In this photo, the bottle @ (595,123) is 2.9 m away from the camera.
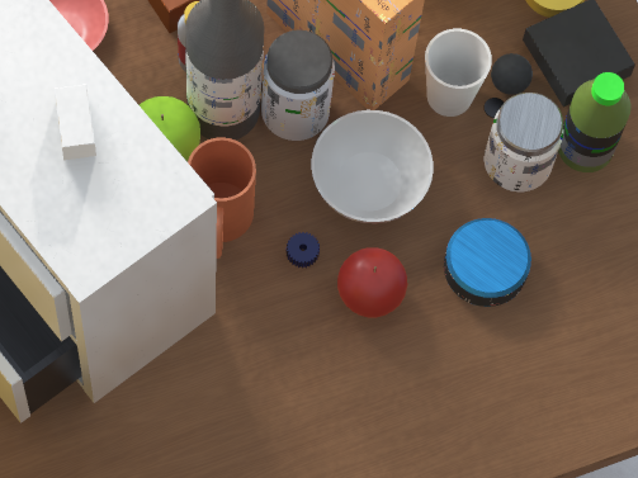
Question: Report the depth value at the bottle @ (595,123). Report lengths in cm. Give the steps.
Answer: Depth ≈ 290.0 cm (your figure)
No estimate is needed, so the answer is 290.0 cm.
